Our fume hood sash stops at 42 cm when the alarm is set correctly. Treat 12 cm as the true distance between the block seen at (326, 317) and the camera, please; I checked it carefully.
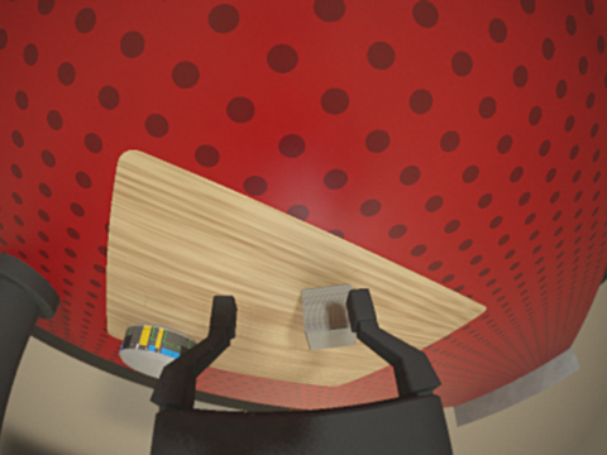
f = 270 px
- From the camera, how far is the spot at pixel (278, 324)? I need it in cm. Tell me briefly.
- 16 cm from the camera.
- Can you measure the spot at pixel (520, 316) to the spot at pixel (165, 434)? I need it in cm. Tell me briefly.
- Straight line: 30 cm.
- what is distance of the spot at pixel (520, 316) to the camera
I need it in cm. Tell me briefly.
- Depth: 21 cm.
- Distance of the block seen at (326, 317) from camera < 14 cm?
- yes
